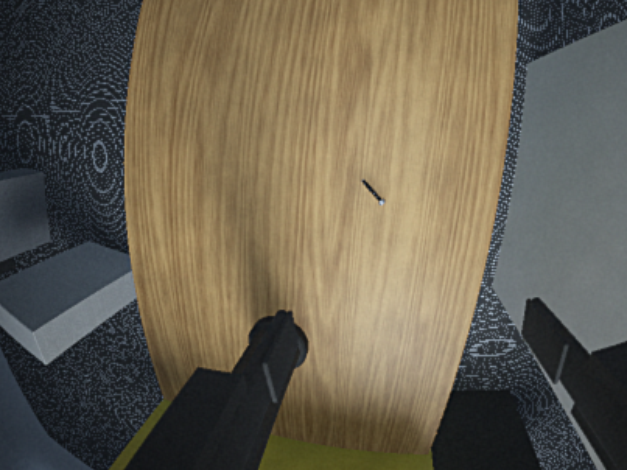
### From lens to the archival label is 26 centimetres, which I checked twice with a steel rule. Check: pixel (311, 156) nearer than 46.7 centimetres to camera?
Yep.

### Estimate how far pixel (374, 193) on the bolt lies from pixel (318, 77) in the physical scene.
Around 15.5 centimetres.

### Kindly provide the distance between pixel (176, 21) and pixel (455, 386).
Around 172.1 centimetres.

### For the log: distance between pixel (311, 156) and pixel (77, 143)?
Around 179.9 centimetres.

